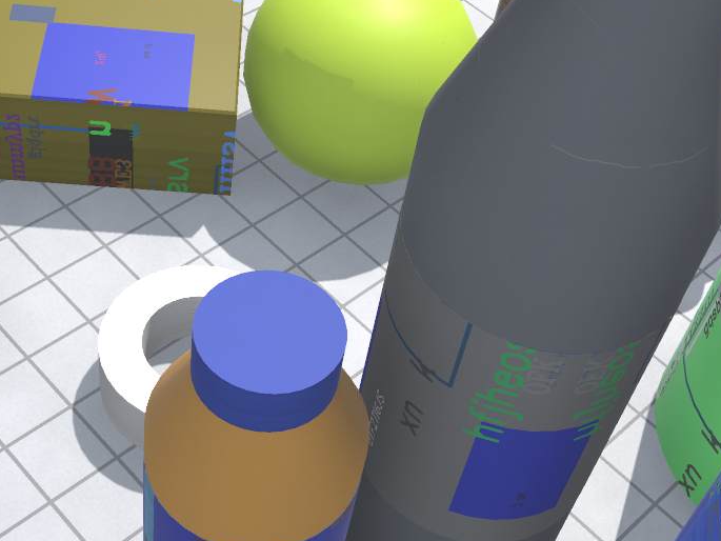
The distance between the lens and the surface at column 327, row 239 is 0.395 m.
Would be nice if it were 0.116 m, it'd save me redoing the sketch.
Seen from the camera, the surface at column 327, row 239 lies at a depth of 0.395 m.
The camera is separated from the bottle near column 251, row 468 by 0.237 m.
